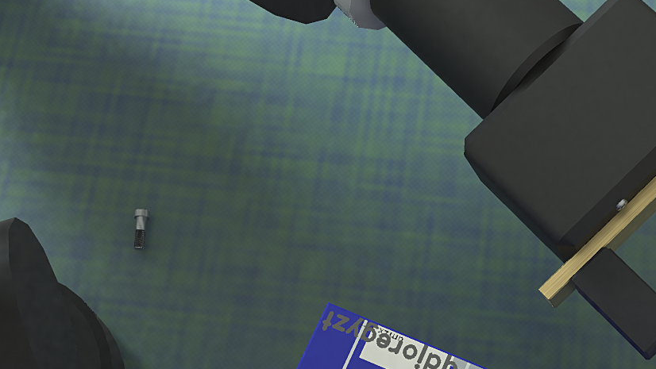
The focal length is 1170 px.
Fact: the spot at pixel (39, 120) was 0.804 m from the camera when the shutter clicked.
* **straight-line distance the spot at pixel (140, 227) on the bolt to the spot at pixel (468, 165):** 0.216 m
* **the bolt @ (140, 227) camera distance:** 0.759 m
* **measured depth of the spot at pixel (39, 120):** 0.804 m
